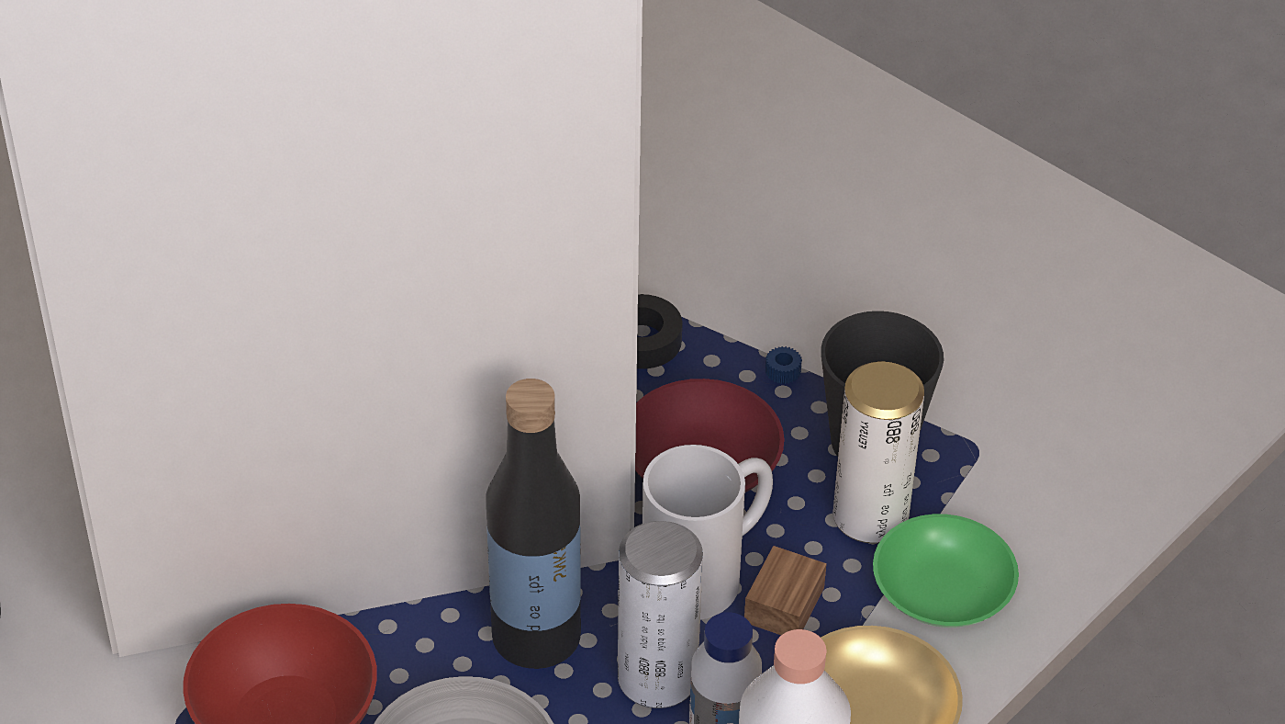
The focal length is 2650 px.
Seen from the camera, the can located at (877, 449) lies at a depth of 5.8 ft.
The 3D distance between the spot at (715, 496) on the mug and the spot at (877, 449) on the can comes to 0.4 ft.
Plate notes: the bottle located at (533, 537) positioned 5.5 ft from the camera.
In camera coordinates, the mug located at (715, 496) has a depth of 5.9 ft.
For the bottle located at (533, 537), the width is 0.2 ft.
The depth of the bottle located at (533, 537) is 5.5 ft.
